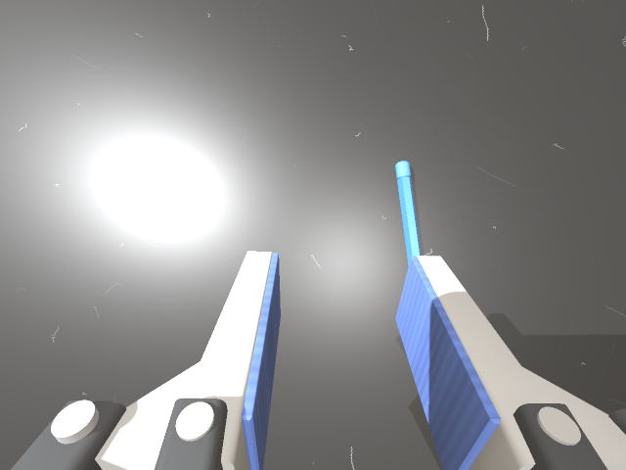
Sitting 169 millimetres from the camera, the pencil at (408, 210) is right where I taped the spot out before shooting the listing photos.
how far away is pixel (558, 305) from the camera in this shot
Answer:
166 millimetres
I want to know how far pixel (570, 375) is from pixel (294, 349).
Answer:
149 millimetres
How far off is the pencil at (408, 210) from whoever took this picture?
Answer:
169 millimetres
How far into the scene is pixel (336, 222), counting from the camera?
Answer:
179 millimetres
